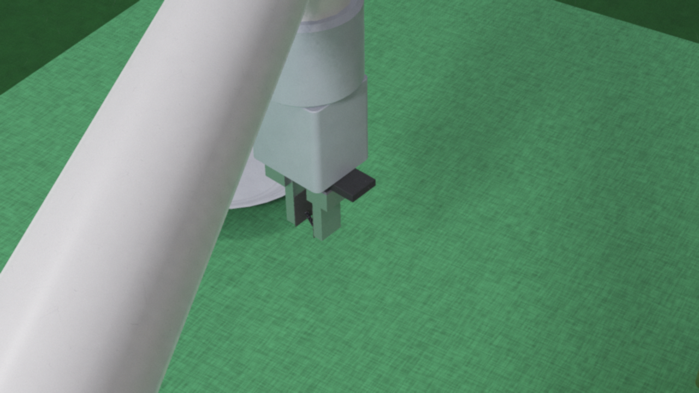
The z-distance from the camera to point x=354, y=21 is 28.8 inches.
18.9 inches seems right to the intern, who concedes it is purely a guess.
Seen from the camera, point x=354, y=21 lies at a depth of 28.8 inches.
